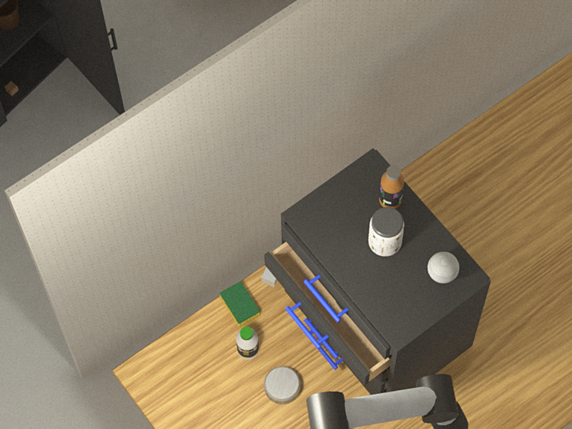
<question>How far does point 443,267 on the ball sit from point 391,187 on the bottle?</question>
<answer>0.2 metres.</answer>
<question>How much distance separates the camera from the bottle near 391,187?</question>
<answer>3.48 metres.</answer>
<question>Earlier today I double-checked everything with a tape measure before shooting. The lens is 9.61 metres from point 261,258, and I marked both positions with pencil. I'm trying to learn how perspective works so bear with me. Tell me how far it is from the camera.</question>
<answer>9.61 metres.</answer>
